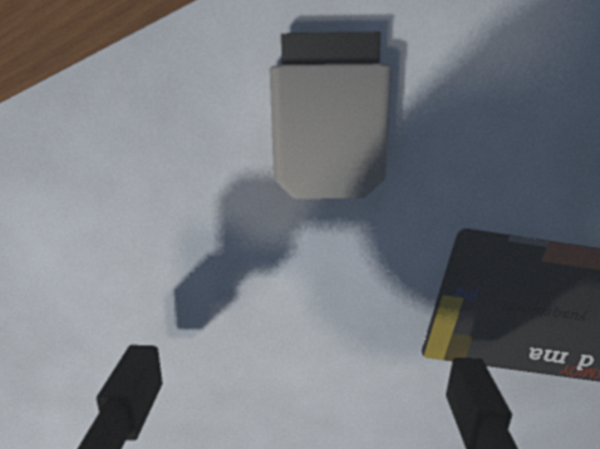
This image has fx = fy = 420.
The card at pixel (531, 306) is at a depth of 153mm.
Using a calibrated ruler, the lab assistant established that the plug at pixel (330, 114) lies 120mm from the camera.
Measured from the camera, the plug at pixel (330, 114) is 120mm away.
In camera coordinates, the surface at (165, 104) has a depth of 130mm.
